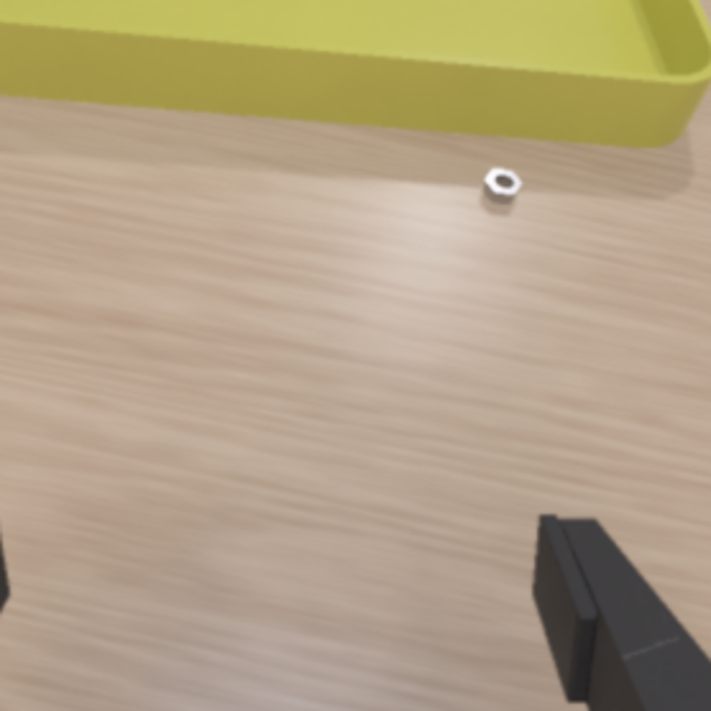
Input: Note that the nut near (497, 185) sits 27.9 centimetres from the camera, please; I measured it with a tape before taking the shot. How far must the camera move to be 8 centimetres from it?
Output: It works out to 19.9 centimetres.
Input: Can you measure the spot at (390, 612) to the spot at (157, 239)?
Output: Straight line: 12 centimetres.
